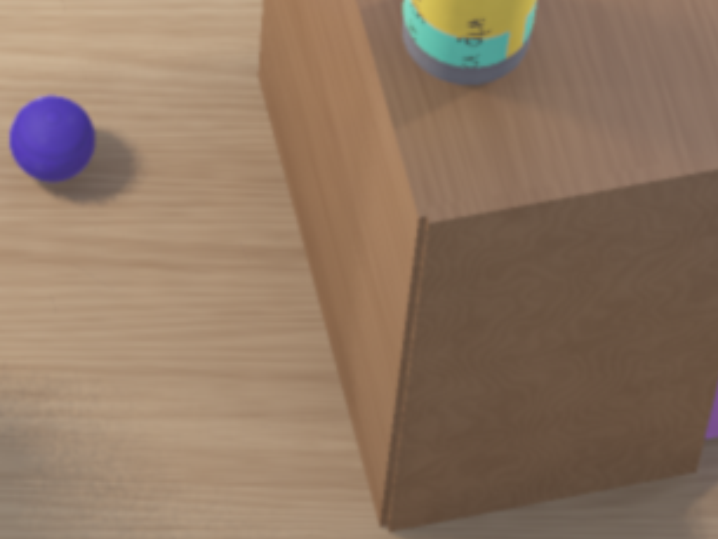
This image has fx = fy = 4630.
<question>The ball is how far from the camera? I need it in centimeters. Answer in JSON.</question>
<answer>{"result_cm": 227}</answer>
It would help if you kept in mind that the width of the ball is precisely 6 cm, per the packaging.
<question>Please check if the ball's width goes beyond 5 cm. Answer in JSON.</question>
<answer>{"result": true}</answer>
